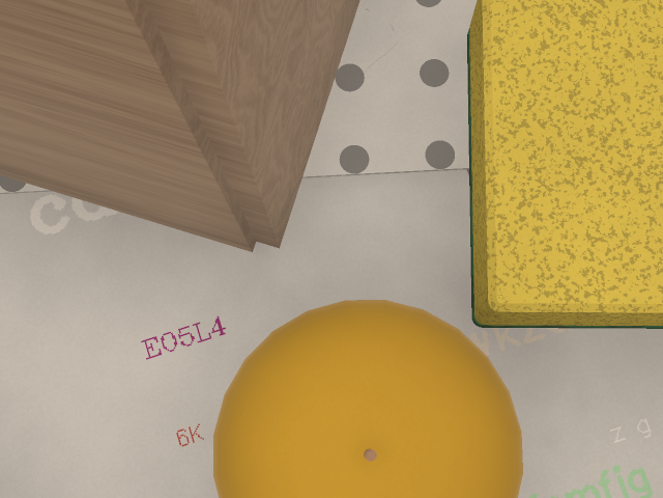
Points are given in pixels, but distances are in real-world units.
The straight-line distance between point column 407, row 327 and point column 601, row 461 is 8.9 centimeters.
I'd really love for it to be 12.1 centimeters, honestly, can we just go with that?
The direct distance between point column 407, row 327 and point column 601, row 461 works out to 8.9 centimeters.
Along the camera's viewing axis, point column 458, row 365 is 24.7 centimeters out.
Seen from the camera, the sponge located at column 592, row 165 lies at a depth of 27.5 centimeters.
